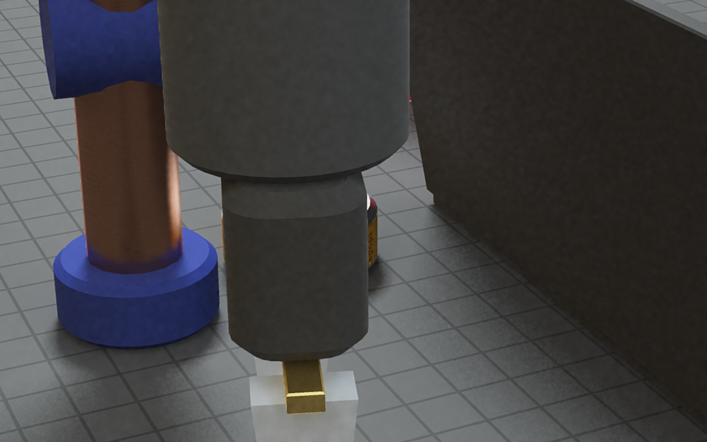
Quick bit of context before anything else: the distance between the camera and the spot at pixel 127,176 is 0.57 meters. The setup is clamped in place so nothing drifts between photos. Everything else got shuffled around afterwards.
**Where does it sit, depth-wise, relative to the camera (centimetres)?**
The answer is 57 cm.

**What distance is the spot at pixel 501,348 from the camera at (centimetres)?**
It's 58.8 cm away.

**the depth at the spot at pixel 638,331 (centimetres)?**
55.7 cm.

